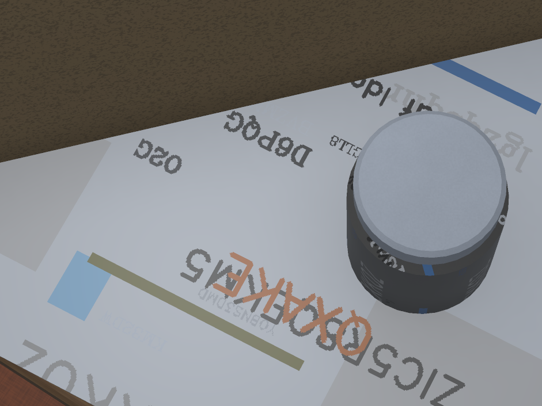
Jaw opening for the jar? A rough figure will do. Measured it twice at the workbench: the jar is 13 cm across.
Using the given value, 13 cm.
